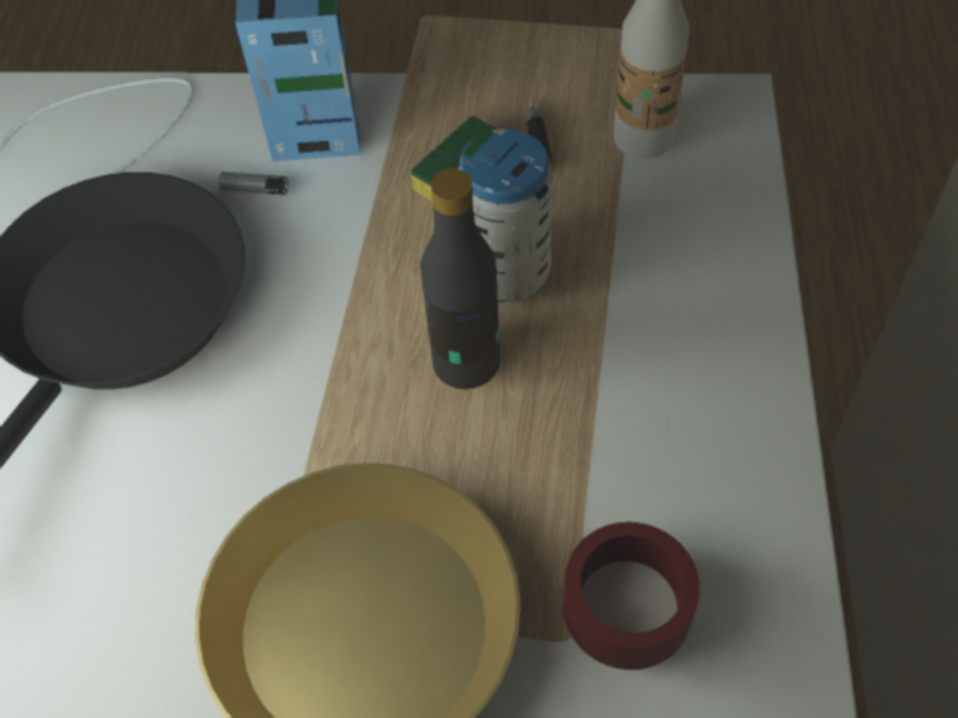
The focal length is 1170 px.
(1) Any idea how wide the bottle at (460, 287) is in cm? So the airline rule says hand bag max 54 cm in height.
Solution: 5.7 cm
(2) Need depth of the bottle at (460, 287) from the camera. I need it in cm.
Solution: 89.9 cm
